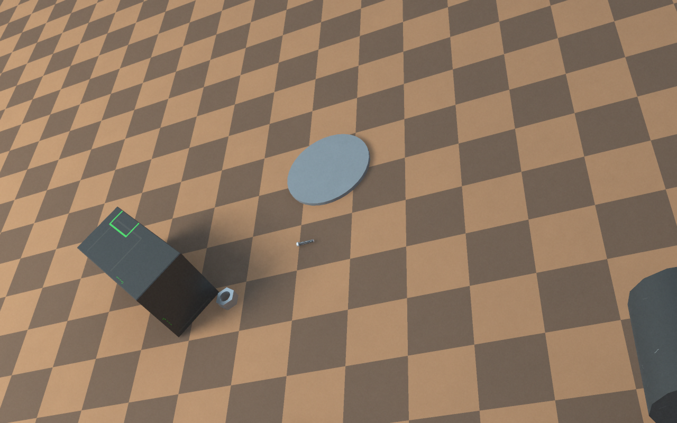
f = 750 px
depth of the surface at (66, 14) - 1.419 m.
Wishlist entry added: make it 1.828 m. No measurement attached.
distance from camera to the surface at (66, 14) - 1.419 m.
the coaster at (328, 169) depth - 0.843 m.
